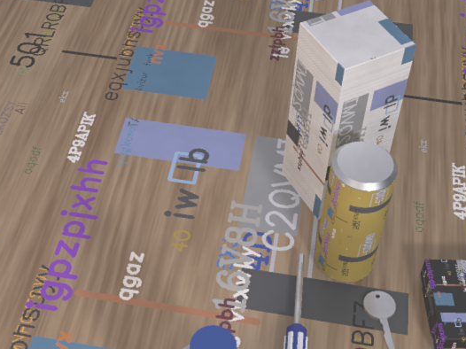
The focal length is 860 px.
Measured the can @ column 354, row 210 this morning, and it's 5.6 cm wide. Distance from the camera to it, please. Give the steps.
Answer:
Physical size = 5.6 cm (from the question)
Edge pixels: (323, 204), (385, 219)
Size in pixels = √((385 - 323)² + (219 - 204)²) = 64 px
Depth = focal length · physical size / size in pixels = 860 · 5.6 / 64 = 75.2 cm
